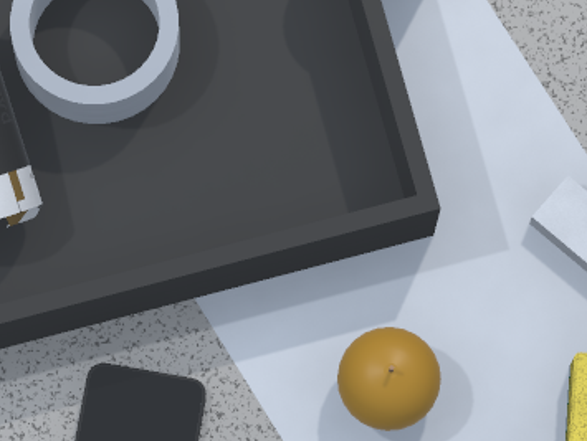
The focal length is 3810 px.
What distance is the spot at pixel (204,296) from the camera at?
2.23 m

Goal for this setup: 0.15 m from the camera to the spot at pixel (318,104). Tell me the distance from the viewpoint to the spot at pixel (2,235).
2.23 m

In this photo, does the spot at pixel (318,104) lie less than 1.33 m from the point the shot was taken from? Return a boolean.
false

